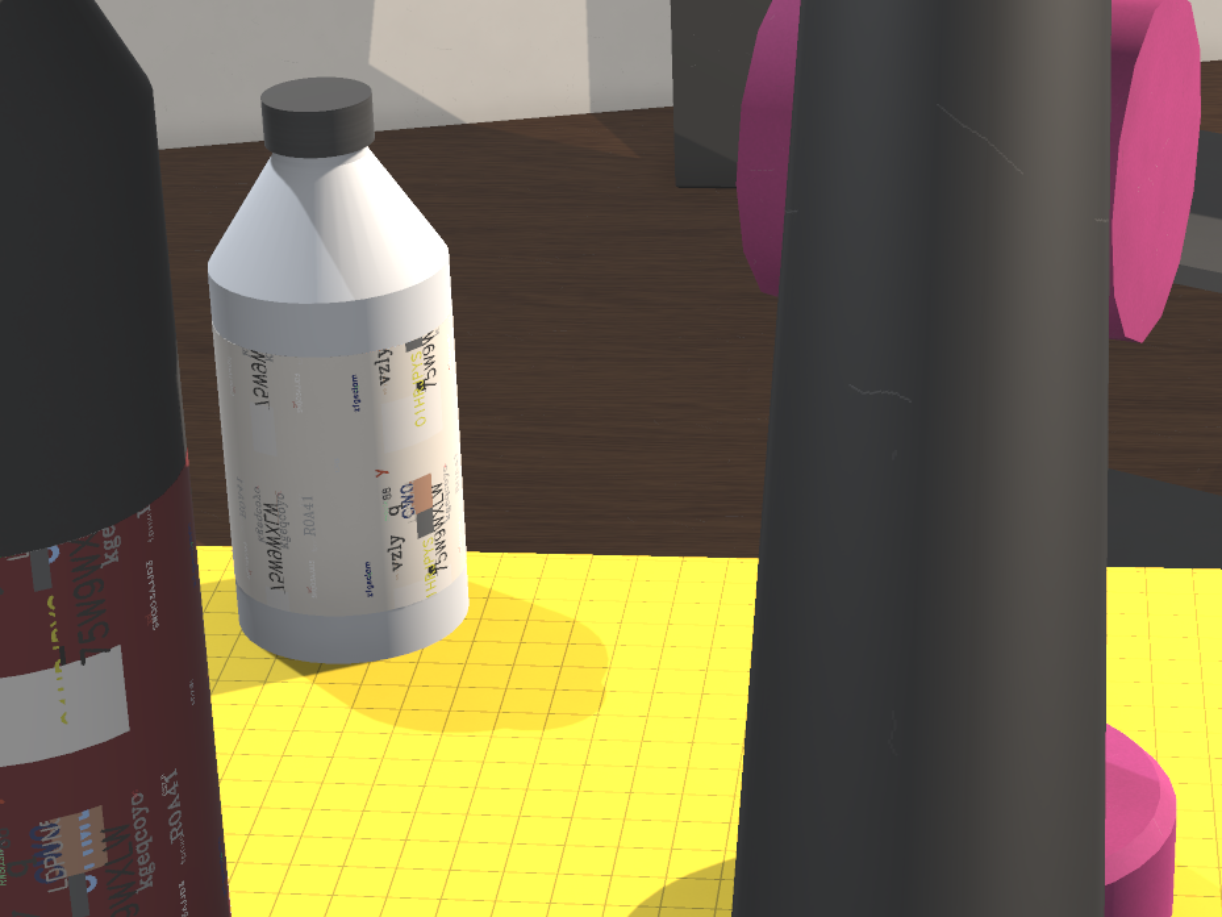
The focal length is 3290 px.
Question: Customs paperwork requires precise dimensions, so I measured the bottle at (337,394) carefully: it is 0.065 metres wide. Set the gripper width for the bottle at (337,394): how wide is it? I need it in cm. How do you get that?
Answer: Actual size ≈ 6.5 cm (from the question)
No estimate is needed, so the answer is 6.5 cm.
